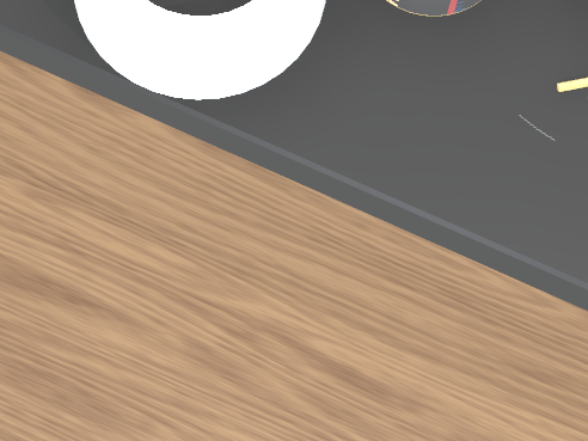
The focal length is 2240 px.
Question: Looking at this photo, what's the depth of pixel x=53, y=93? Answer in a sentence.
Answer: That's 175 centimeters.

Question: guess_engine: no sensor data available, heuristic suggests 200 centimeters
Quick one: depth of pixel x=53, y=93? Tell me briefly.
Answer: Depth: 175 centimeters.

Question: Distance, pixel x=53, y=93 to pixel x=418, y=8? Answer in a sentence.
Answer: I get 80 centimeters.

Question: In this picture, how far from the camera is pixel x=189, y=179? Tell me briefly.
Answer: Roughly 174 centimeters.

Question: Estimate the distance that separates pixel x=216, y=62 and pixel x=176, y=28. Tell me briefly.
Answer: Roughly 2 centimeters in a straight line.

